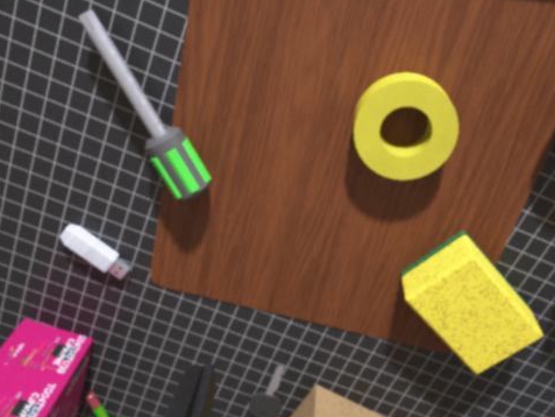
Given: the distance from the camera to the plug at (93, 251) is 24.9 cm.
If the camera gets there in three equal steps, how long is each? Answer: 8.3 cm
